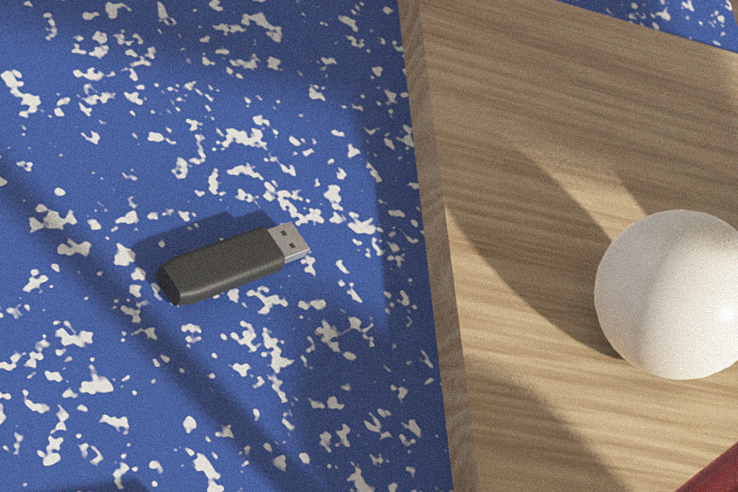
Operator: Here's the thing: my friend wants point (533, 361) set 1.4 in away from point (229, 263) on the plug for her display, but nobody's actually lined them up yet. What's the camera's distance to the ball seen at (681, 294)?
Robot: approx. 18.7 in
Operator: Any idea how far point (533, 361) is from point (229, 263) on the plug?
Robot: approx. 4.2 in
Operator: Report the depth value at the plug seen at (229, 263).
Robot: approx. 18.7 in
